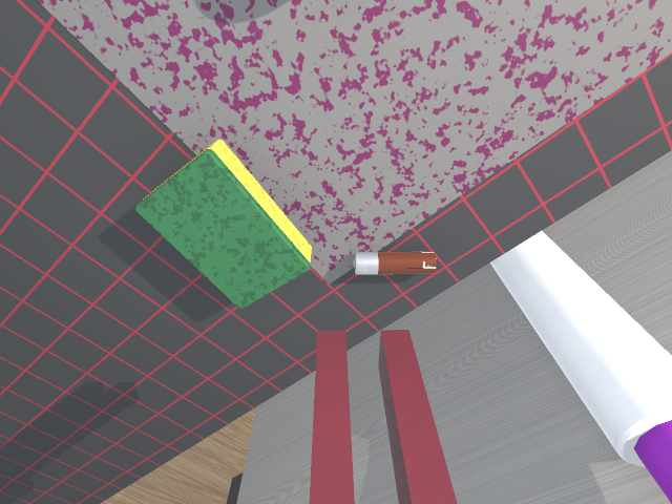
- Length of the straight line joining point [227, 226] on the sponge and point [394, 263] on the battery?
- 4 inches
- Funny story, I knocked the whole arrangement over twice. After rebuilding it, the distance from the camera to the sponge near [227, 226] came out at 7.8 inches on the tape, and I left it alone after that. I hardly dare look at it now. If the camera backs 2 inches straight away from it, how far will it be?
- 9.8 inches
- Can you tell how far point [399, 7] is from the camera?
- 6.7 inches
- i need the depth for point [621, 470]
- 14.4 inches
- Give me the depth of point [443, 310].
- 27.1 inches
